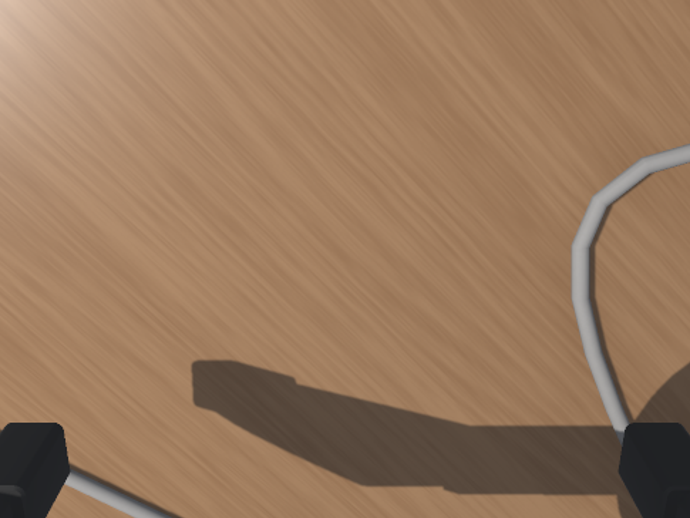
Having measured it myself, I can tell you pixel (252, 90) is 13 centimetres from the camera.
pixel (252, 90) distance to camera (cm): 13
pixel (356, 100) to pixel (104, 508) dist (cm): 10
